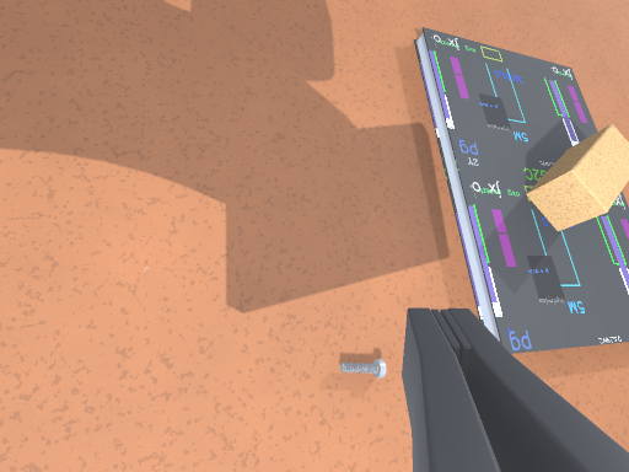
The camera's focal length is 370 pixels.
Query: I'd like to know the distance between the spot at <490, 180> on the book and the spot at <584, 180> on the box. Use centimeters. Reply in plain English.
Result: About 4.5 cm.
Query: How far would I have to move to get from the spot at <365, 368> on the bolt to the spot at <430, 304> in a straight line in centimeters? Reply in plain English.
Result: The distance is about 5.2 cm.
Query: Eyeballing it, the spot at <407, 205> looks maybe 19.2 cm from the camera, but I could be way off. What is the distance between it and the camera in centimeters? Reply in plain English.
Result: Roughly 20.5 cm from the viewpoint.
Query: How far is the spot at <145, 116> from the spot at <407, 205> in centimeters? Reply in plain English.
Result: My estimate is 14 cm.
